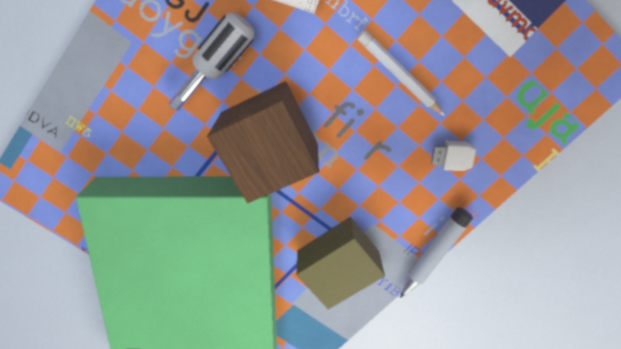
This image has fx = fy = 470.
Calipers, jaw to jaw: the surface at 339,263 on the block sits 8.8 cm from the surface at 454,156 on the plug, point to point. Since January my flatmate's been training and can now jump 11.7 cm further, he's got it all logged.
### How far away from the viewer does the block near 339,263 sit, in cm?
26.6 cm.

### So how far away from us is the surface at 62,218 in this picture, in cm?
28.2 cm.

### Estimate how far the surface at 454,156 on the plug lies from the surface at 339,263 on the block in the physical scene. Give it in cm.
8.8 cm.

